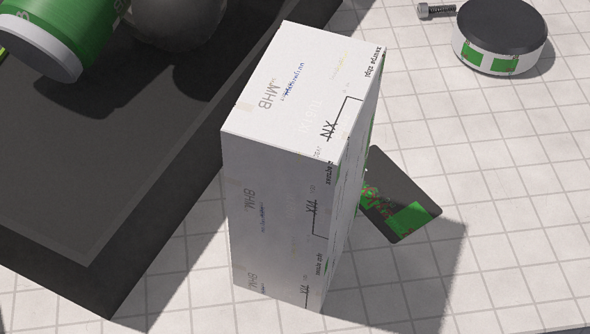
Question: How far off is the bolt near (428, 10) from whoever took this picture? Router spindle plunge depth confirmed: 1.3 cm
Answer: 68.8 cm

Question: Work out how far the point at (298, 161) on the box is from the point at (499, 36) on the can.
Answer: 34.2 cm

